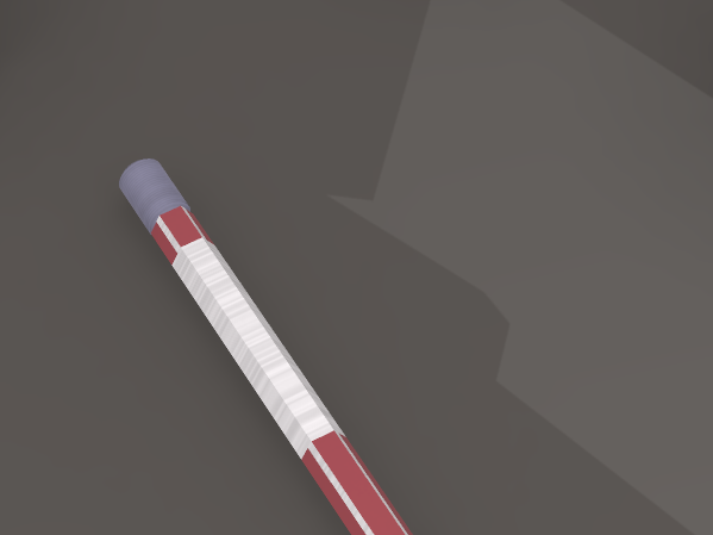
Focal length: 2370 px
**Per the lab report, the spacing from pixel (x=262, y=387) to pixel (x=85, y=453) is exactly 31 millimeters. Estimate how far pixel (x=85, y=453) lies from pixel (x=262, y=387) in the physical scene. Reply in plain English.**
In the real scene, pixel (x=262, y=387) and pixel (x=85, y=453) are separated by 31 millimeters, point to point.

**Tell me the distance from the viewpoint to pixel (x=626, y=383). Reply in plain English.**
Measured from the camera, pixel (x=626, y=383) is 395 millimeters away.

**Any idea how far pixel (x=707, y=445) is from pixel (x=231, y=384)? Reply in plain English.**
The straight-line distance between pixel (x=707, y=445) and pixel (x=231, y=384) is 80 millimeters.

